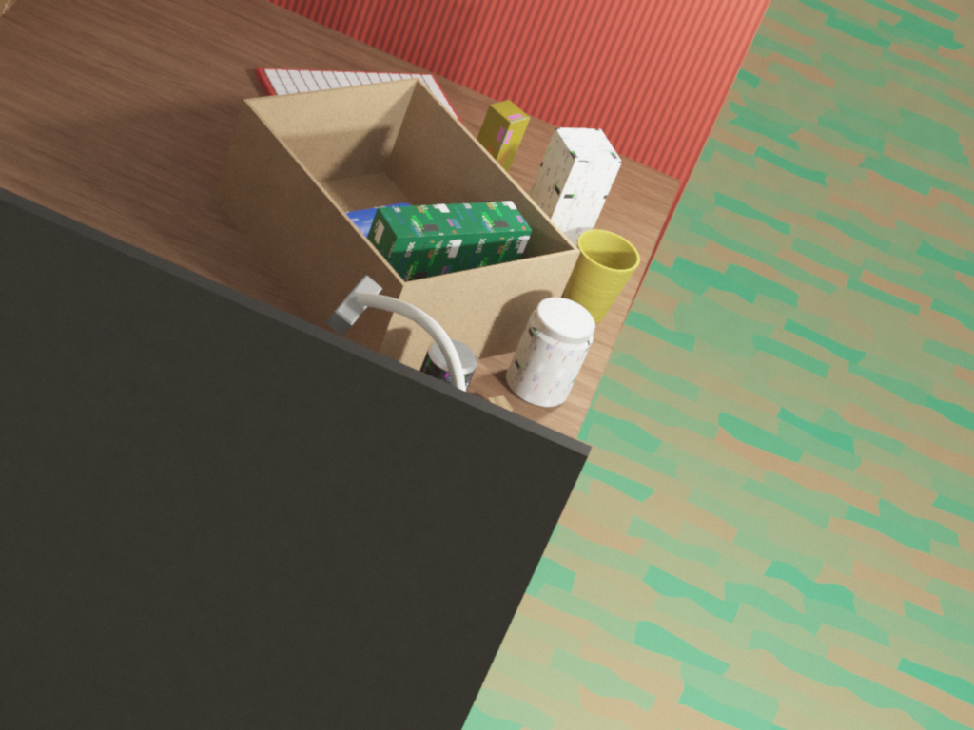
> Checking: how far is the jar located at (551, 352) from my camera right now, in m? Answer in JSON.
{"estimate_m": 3.19}
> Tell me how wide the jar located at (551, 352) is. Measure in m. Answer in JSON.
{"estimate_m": 0.09}
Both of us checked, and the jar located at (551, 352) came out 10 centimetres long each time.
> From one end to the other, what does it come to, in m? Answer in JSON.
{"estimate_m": 0.1}
